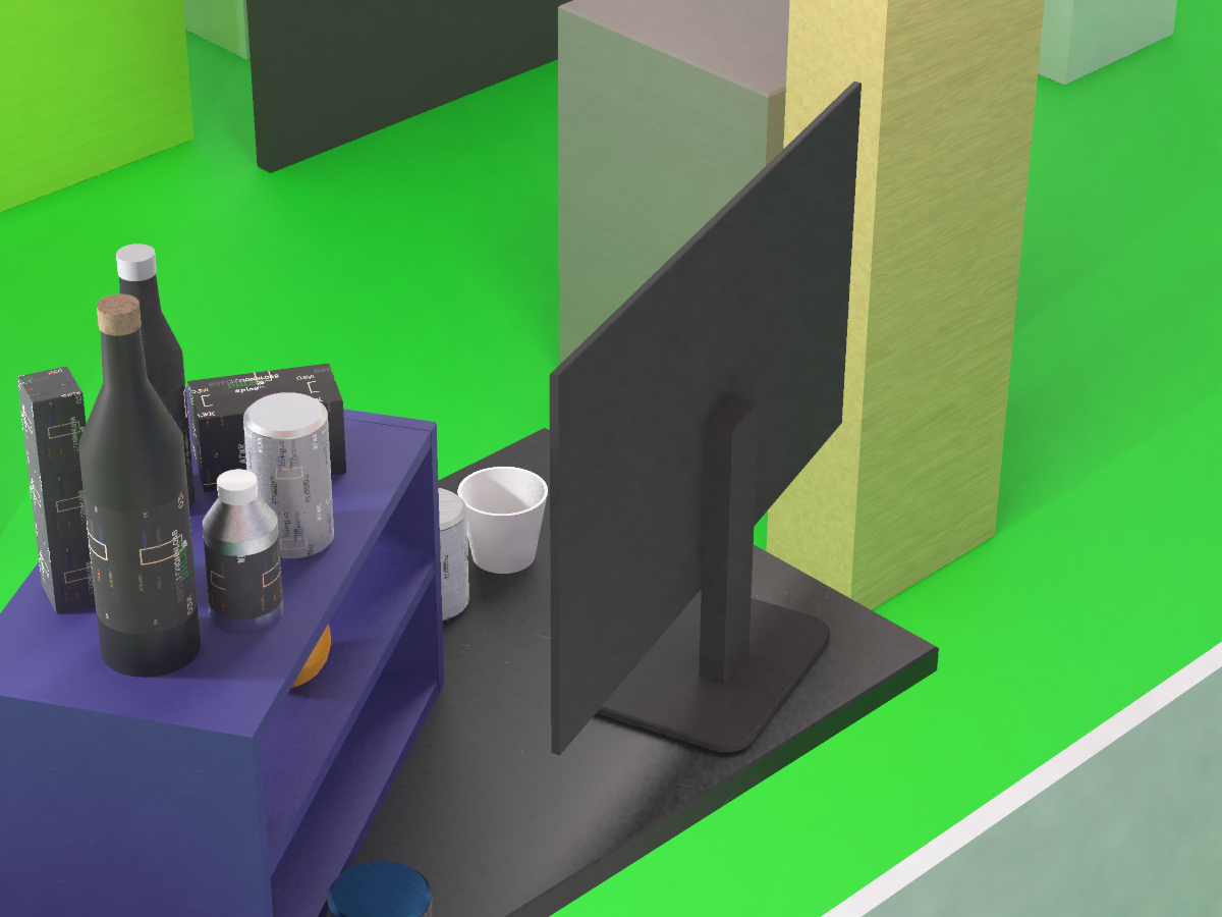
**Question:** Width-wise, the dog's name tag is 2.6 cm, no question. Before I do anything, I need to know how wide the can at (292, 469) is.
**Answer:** About 6 cm

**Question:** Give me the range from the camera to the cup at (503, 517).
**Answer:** About 276 cm

